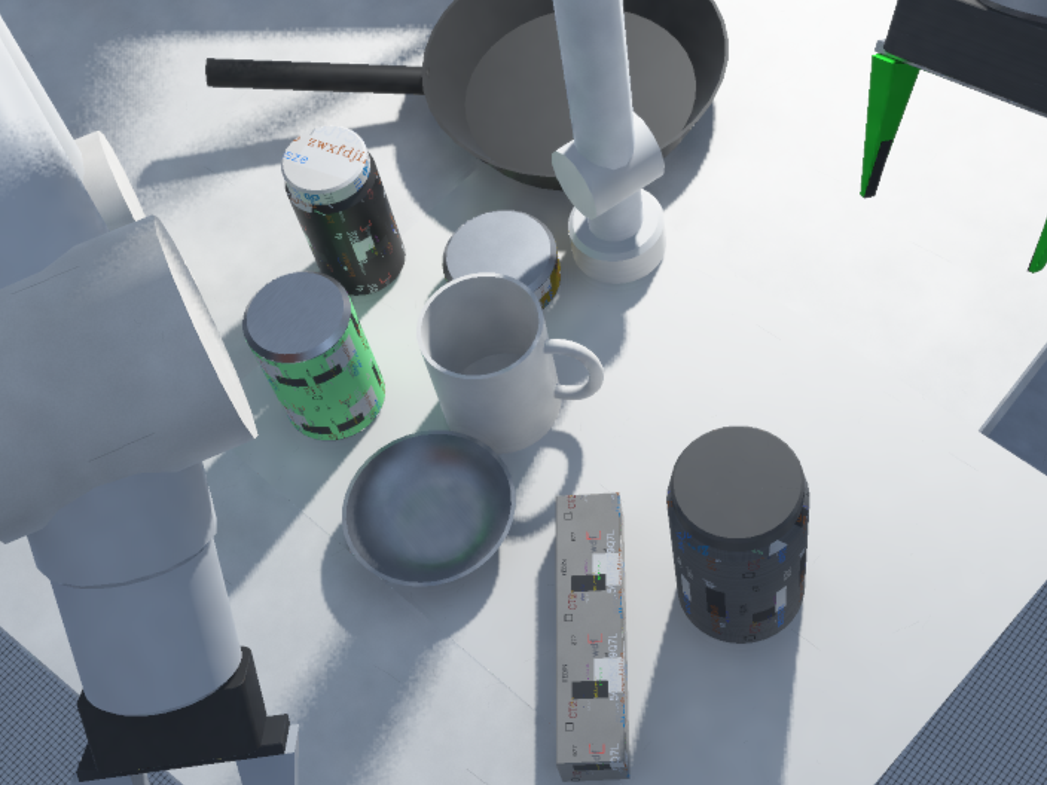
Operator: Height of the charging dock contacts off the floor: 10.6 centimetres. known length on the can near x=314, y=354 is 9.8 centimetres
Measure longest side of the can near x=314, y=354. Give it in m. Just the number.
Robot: 0.098
